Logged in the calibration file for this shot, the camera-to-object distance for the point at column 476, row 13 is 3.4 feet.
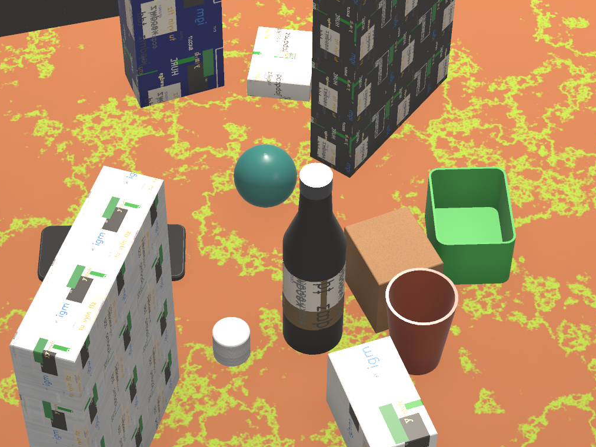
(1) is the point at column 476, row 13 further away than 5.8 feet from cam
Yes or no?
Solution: no
